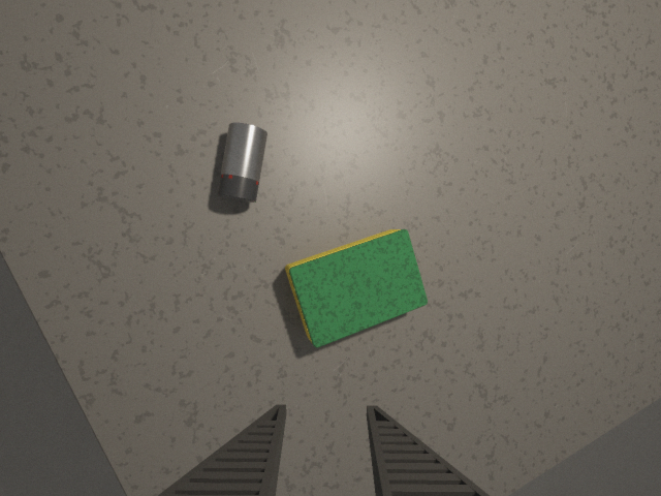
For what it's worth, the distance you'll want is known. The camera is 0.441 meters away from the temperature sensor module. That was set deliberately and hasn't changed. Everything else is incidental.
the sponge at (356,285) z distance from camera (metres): 0.345
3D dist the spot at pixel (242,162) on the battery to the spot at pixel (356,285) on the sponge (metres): 0.144
